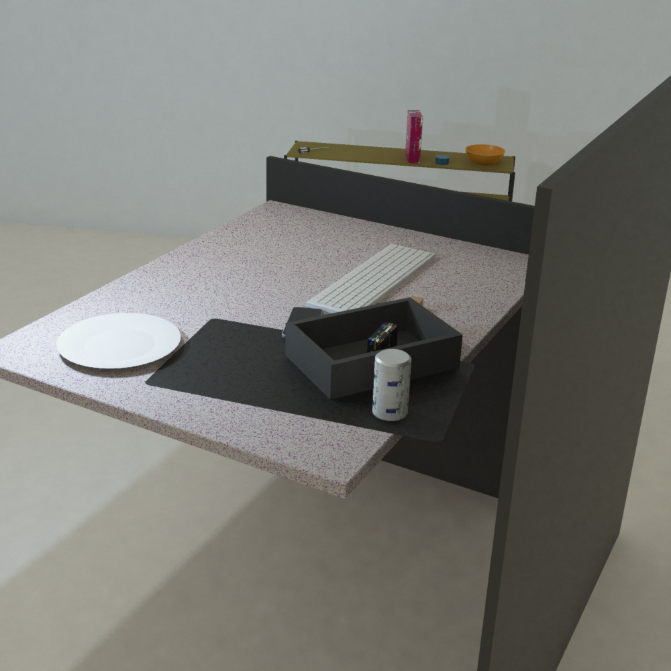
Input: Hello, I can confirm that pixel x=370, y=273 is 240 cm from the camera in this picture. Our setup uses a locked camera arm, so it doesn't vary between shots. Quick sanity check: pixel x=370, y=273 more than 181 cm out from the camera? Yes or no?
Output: Yes.
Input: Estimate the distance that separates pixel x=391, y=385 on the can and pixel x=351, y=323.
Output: Going straight from pixel x=391, y=385 on the can to pixel x=351, y=323 covers 32 cm.
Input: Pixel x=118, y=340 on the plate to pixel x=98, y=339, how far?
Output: The 3D distance between pixel x=118, y=340 on the plate and pixel x=98, y=339 comes to 4 cm.
